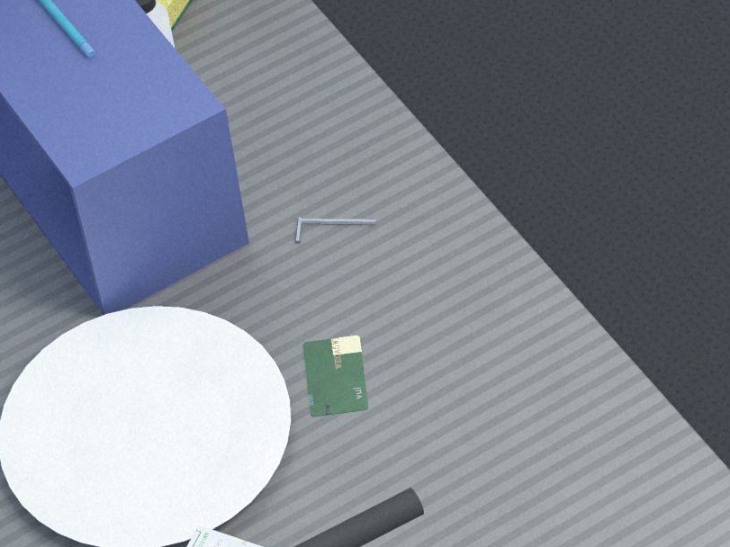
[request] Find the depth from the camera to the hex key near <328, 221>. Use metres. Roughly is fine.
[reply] ~2.6 m
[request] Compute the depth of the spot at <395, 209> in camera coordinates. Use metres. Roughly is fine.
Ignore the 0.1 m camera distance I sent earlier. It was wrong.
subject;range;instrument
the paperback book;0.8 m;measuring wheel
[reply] ~2.6 m
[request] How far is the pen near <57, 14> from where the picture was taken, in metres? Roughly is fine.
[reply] ~2.5 m
